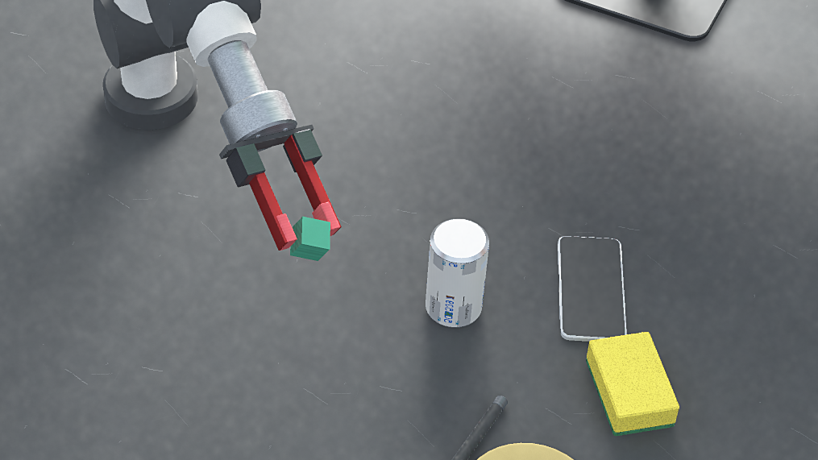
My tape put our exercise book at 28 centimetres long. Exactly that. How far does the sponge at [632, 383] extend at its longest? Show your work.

Distance from the camera ≈ 193.3 cm
Edge pixels: (615, 337), (649, 430)
Size in pixels = √((649 − 615)² + (430 − 337)²) = 99 px
Focal length ≈ 1740 px
True size = distance from the camera × size in pixels / focal length = 193.3 × 99 / 1740 = 11.0 cm
